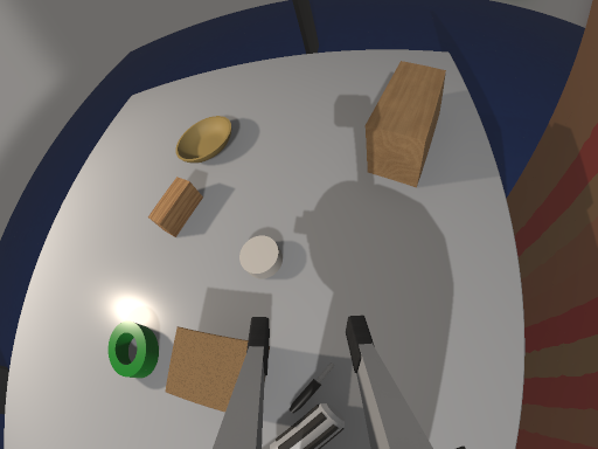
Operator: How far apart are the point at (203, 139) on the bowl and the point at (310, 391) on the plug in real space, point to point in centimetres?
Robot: About 32.2 cm
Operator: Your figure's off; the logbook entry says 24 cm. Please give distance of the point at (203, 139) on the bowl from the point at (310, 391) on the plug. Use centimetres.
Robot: 24 cm
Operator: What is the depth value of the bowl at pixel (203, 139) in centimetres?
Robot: About 26.1 cm
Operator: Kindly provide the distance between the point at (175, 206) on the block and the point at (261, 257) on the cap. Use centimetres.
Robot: About 8.4 cm
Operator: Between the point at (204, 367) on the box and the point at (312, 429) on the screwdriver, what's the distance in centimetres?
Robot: About 6.3 cm
